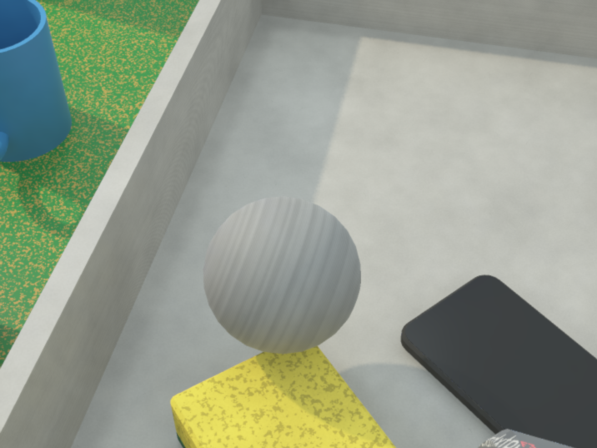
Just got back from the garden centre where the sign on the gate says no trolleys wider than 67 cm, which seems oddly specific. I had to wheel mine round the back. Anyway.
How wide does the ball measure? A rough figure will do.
~7 cm.

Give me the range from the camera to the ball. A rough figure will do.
~36 cm.

